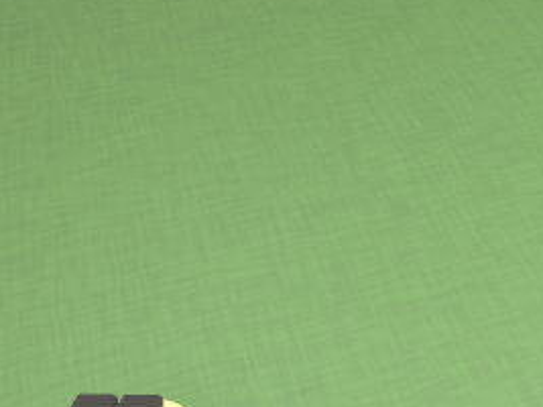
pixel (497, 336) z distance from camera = 31 centimetres
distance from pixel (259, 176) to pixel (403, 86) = 14 centimetres
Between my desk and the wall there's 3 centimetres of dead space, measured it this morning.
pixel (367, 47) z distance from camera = 44 centimetres
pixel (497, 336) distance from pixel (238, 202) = 18 centimetres
